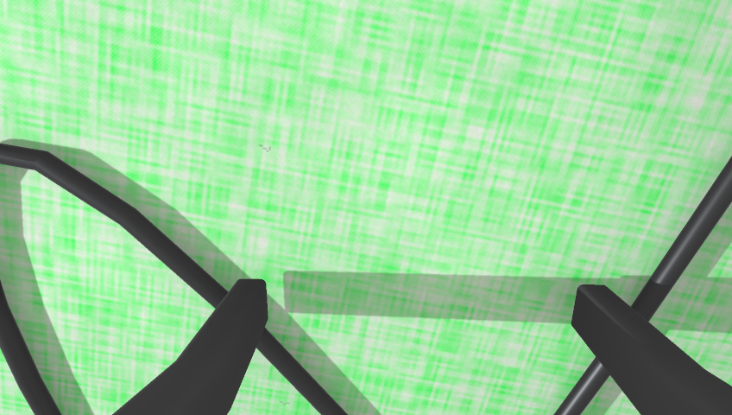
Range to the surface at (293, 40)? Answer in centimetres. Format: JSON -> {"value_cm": 8.6}
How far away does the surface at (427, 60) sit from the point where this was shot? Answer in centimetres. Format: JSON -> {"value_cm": 8.7}
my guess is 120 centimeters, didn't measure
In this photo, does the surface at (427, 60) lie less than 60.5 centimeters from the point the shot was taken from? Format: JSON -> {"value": true}
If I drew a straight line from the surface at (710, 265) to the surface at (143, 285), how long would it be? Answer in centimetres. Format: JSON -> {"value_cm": 12.8}
